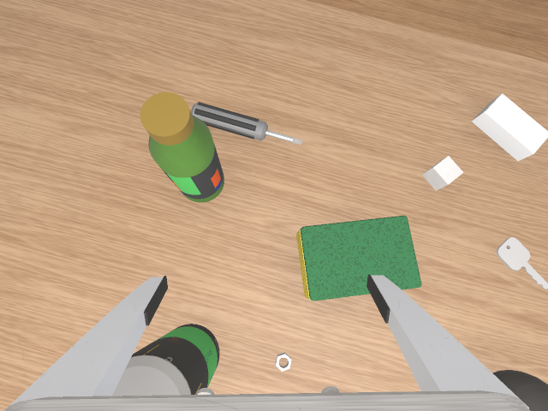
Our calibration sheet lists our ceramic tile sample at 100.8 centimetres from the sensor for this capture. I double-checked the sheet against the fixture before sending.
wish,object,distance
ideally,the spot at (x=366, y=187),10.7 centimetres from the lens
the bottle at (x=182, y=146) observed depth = 21.1 centimetres
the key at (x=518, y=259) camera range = 32.2 centimetres
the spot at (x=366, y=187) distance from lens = 33.3 centimetres
